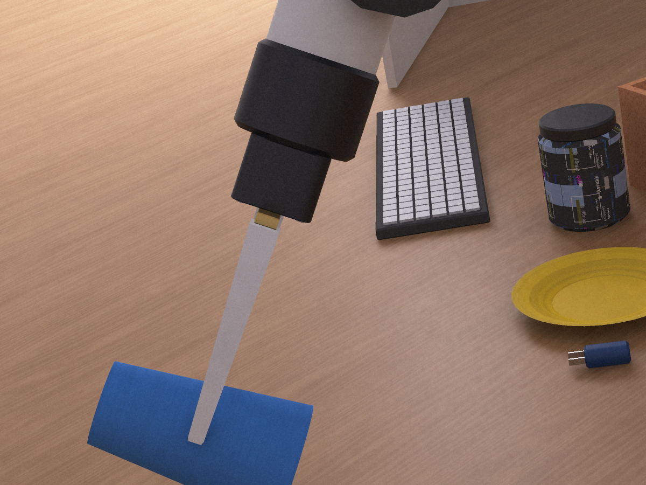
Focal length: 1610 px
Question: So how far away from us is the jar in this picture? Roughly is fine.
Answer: 68 in

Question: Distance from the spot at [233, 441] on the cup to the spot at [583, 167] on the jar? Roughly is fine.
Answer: 37 in

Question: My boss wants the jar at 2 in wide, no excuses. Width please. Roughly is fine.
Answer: 3 in

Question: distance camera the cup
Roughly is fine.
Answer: 34 in

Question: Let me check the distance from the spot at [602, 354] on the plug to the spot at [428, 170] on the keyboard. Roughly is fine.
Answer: 23 in

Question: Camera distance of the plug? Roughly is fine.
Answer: 57 in

